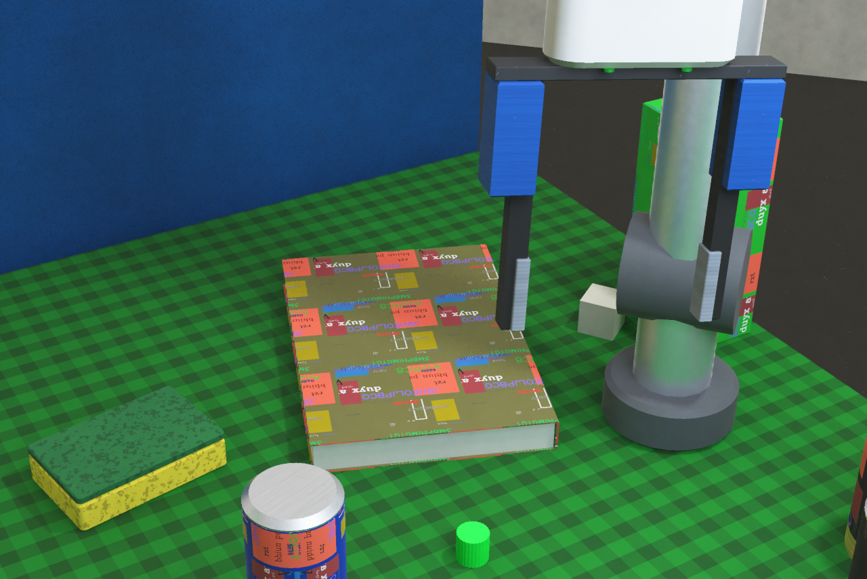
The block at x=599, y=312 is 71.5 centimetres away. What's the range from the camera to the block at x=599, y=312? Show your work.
Distance from the camera = 71.5 cm (from the question)
No estimate is needed, so the answer is 71.5 cm.
